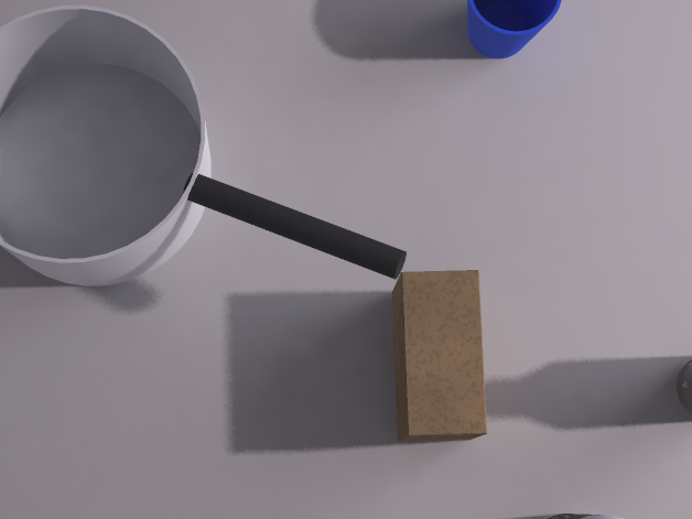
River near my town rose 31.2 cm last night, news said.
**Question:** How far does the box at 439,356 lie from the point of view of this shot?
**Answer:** 92.6 cm

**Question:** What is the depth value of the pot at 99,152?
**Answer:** 103.6 cm

